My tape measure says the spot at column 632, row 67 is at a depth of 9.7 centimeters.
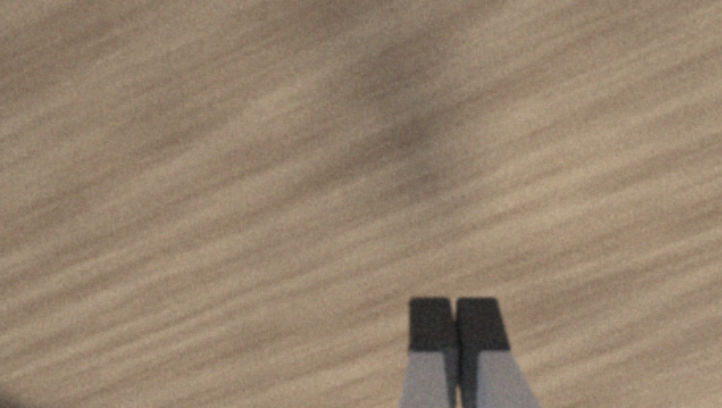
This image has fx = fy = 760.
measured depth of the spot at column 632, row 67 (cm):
9.7
